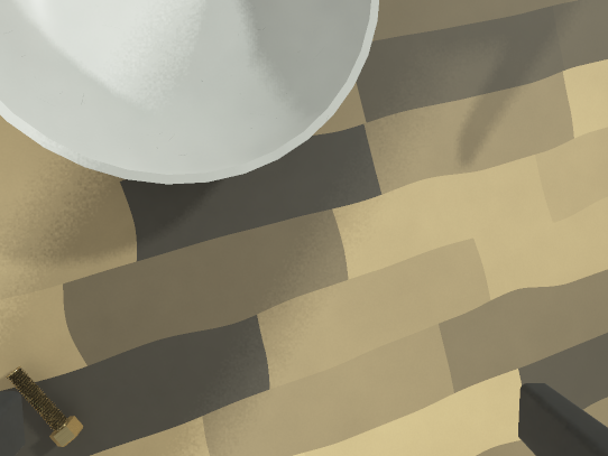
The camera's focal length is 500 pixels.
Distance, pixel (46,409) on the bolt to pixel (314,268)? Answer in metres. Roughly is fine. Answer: roughly 0.11 metres
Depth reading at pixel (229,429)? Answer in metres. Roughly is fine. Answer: roughly 0.2 metres
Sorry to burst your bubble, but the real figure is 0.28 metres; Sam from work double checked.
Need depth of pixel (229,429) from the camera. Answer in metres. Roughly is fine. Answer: 0.28 metres
